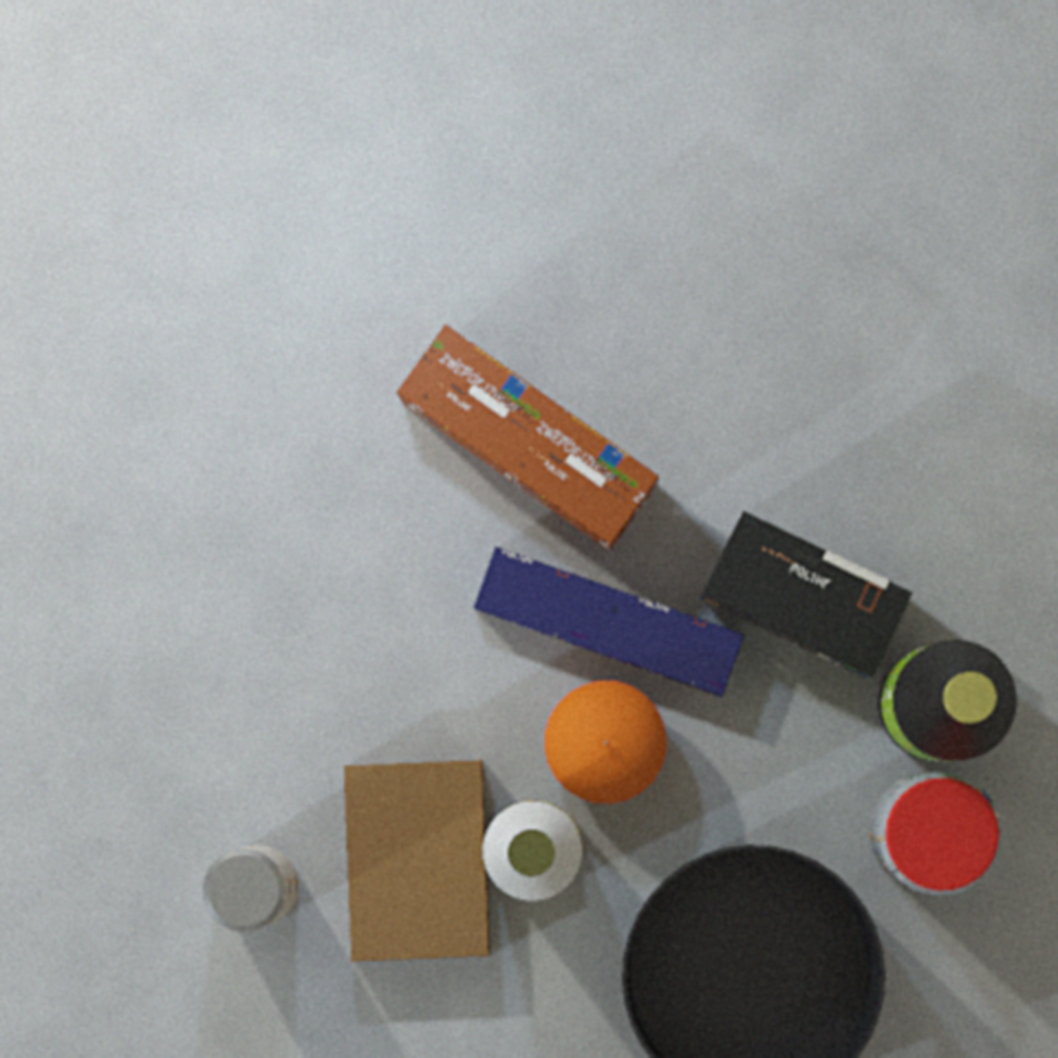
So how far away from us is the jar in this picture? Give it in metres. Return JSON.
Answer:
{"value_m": 2.9}
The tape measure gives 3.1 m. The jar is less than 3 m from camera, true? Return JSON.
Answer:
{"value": false}
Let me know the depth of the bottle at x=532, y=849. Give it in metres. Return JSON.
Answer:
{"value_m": 3}
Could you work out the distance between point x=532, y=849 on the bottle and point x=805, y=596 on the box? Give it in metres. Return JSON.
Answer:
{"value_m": 0.3}
